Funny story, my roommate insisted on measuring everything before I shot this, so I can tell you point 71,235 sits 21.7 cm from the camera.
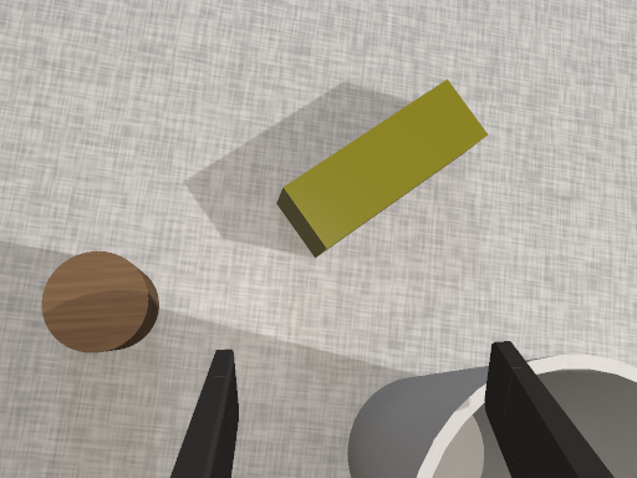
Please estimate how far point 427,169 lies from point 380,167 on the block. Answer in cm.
1.9
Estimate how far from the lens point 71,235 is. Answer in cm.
21.7
